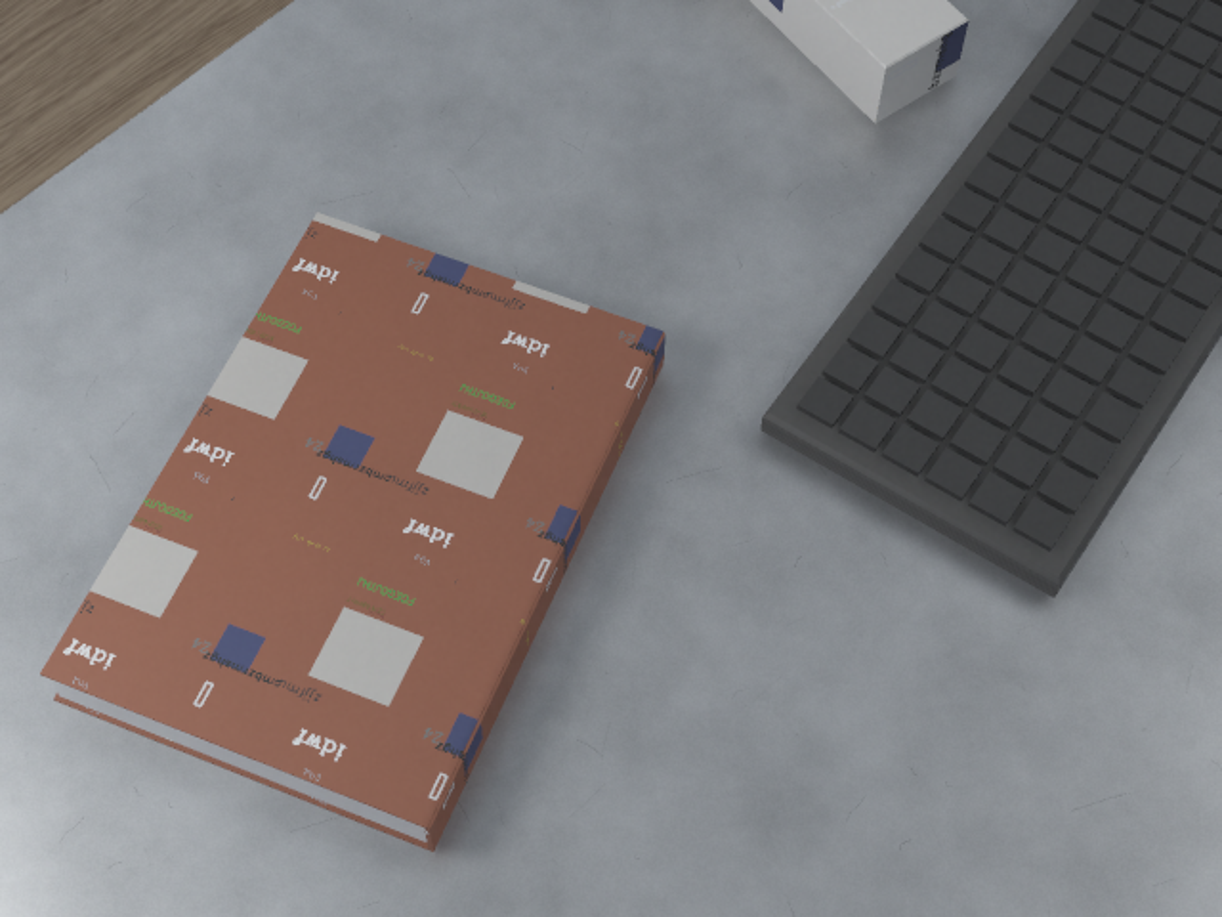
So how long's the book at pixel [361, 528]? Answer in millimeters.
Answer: 221 millimeters
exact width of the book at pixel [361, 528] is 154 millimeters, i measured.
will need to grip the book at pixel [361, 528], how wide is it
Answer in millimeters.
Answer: 154 millimeters
